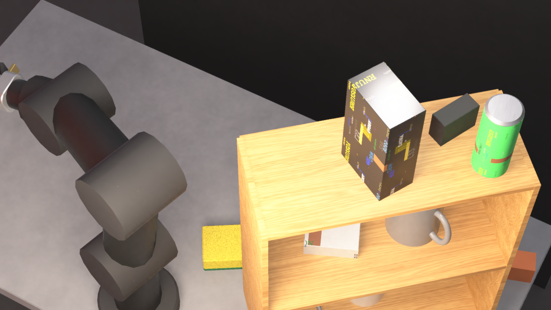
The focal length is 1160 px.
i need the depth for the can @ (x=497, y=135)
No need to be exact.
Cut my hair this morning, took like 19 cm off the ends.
Around 153 cm
